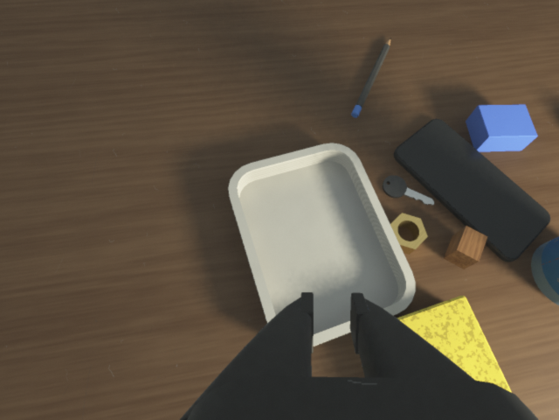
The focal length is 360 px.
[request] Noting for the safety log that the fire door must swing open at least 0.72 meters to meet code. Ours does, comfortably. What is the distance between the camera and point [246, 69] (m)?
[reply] 0.424 meters
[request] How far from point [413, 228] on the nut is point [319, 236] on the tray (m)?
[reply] 0.092 meters
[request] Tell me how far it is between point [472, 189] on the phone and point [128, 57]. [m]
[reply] 0.406 meters
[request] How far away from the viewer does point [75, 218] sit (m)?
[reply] 0.35 meters
